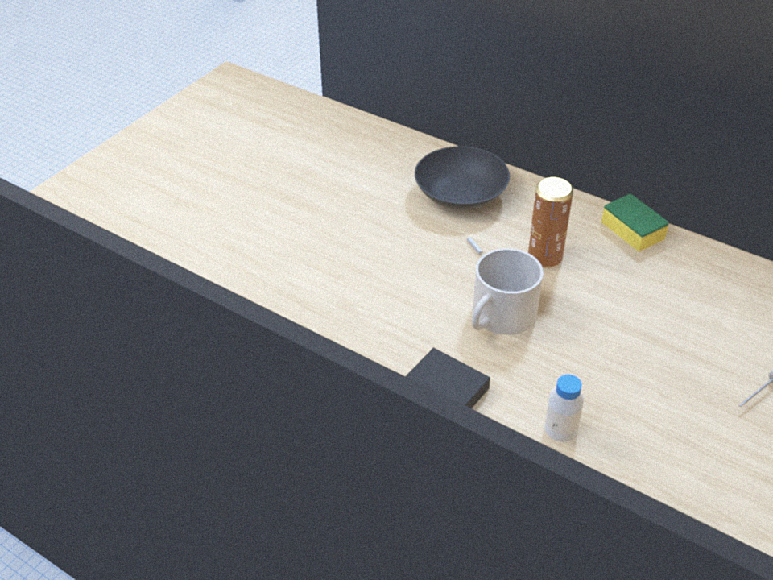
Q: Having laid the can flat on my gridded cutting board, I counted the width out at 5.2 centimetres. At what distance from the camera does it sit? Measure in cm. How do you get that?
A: True span ≈ 5.2 cm (given)
Endpoints: (531, 220), (567, 224)
Span in the image = √((567 - 531)² + (224 - 220)²) = 36 px
Focal length ≈ 970 px
Depth = focal length · true span / span in the image = 970 · 5.2 / 36 = 140.1 cm
